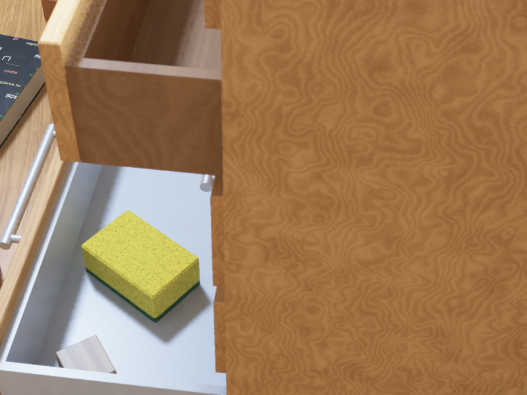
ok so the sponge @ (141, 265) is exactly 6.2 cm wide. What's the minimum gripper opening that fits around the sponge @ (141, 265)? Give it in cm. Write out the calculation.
Physical span = 6.2 cm, as given
So the width is 6.2 cm.
